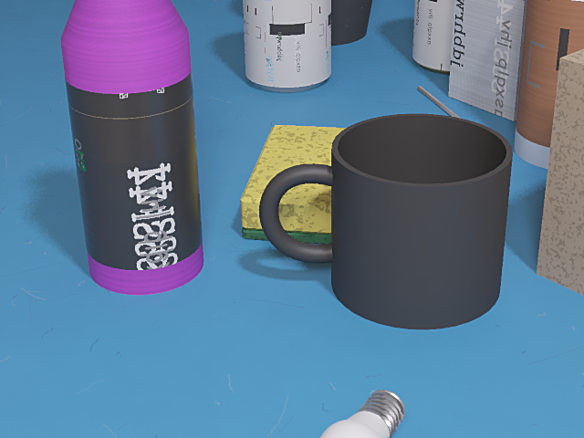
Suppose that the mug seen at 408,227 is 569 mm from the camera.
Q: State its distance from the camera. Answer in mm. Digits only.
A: 569
